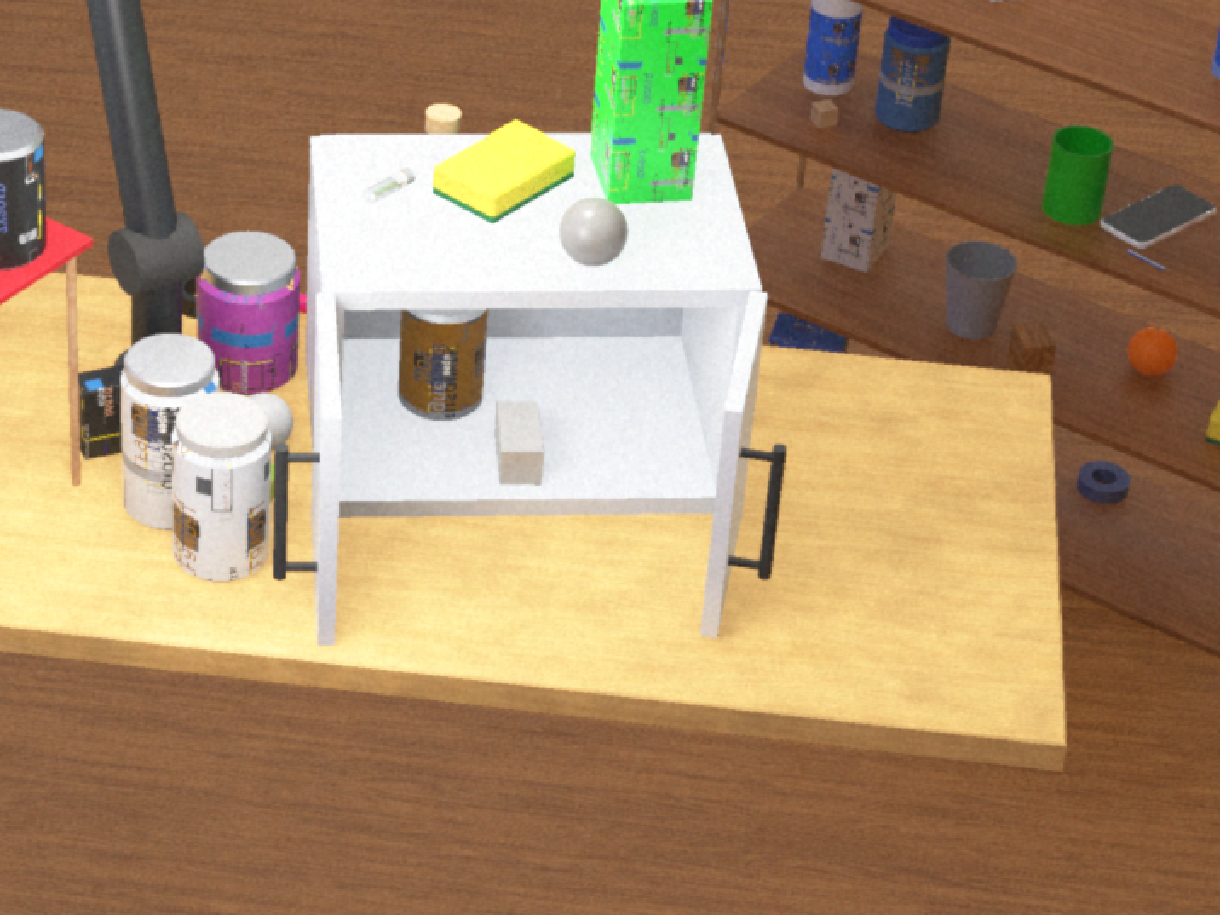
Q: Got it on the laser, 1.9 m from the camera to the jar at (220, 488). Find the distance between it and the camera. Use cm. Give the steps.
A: Distance from the camera ≈ 190.0 cm (as stated)
No estimate is needed, so the answer is 190.0 cm.
